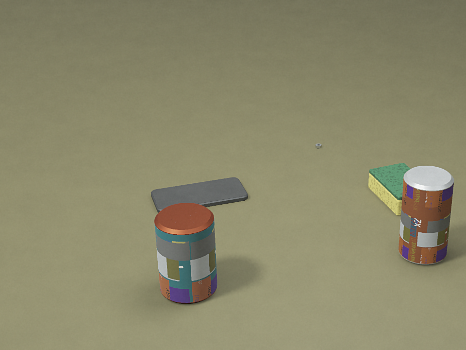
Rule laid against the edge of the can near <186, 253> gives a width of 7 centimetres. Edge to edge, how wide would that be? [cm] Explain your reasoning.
Actual size = 7.0 cm (your figure)
No estimate is needed, so the answer is 7.0 cm.
